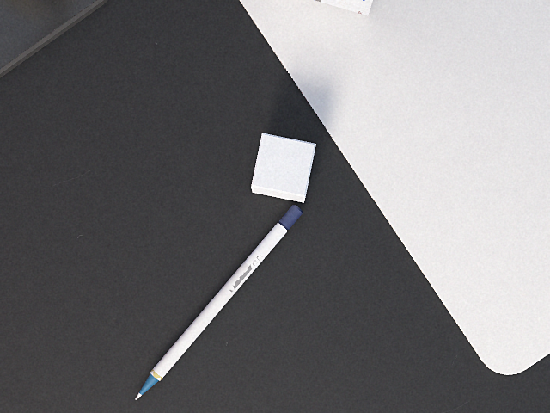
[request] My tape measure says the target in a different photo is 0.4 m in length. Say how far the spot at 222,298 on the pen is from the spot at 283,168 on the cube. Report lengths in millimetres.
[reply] roughly 77 millimeters
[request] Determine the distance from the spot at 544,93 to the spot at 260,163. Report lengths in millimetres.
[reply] roughly 162 millimeters
